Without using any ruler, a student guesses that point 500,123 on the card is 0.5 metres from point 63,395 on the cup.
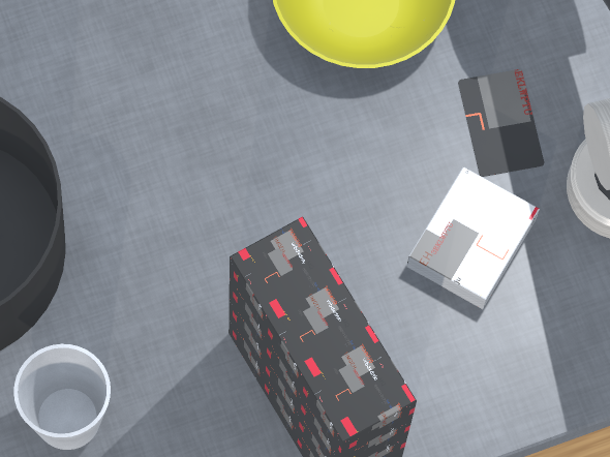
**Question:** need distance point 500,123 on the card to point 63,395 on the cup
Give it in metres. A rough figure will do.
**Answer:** approx. 0.4 metres

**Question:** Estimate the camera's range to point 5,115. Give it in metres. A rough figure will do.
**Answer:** approx. 2.1 metres

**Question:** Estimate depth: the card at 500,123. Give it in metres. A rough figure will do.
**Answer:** approx. 2.2 metres

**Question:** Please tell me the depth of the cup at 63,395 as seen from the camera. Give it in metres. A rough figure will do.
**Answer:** approx. 2.2 metres

